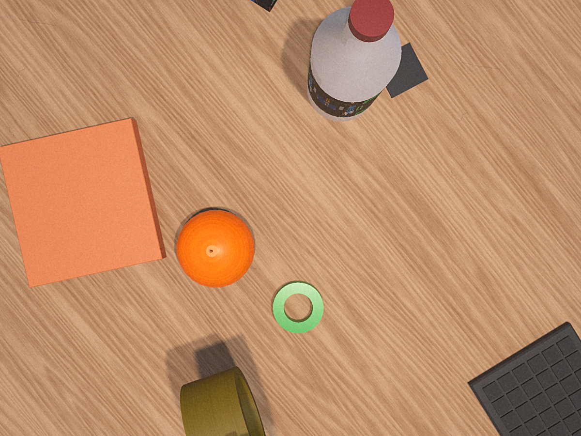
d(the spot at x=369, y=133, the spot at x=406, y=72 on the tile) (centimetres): 7.8
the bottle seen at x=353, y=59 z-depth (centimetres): 54.1
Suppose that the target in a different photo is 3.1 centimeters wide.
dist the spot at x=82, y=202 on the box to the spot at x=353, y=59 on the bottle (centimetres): 35.9
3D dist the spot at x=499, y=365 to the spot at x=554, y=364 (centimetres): 6
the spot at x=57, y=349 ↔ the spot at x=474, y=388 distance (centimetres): 46.5
